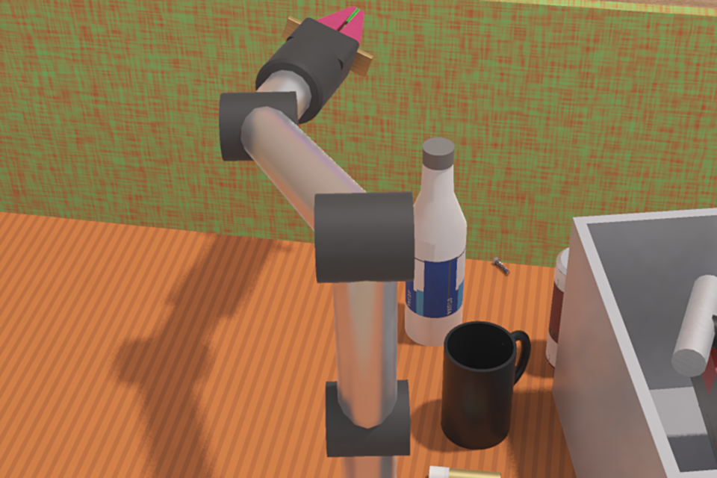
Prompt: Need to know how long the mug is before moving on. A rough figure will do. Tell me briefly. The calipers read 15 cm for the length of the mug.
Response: The overall length of the mug works out to 15 cm.

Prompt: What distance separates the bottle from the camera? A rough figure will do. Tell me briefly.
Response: The bottle is at a depth of 144 cm.

